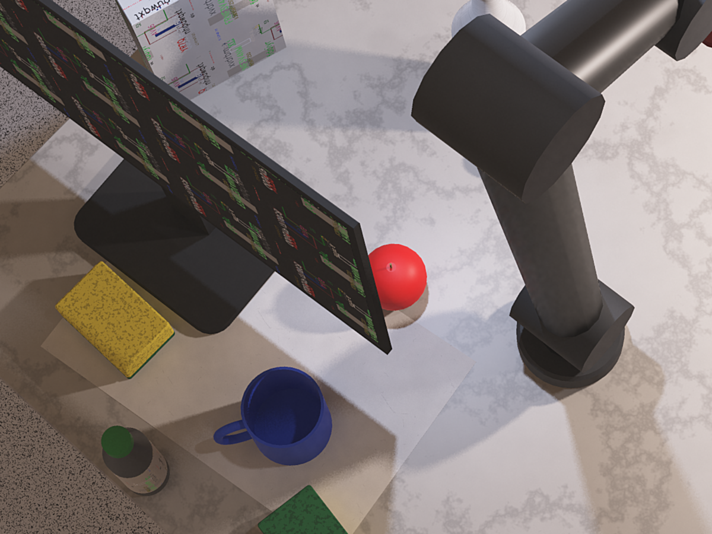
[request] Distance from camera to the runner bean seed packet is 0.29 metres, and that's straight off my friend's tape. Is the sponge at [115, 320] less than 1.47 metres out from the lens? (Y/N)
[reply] N
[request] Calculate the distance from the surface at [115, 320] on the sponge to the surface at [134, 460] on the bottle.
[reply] about 0.2 metres
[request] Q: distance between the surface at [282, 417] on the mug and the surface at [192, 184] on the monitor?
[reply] about 0.3 metres
